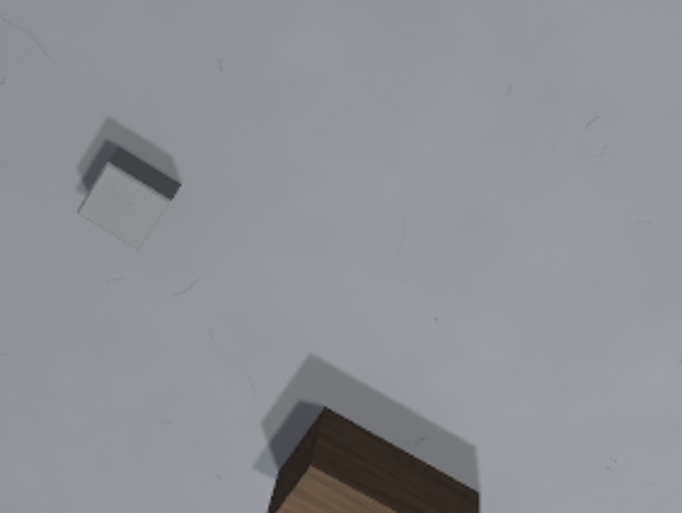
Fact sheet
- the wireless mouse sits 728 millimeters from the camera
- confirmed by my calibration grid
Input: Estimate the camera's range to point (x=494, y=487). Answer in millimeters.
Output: 630 millimeters.
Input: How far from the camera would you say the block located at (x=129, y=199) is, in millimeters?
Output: 564 millimeters.
